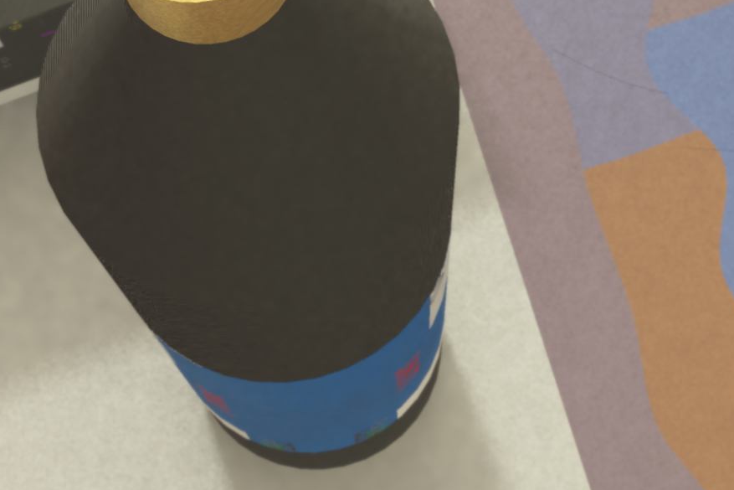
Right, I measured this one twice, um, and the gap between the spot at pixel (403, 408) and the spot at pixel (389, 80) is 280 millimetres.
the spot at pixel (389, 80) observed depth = 383 millimetres
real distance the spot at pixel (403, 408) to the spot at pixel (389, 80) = 280 millimetres
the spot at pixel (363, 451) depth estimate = 674 millimetres
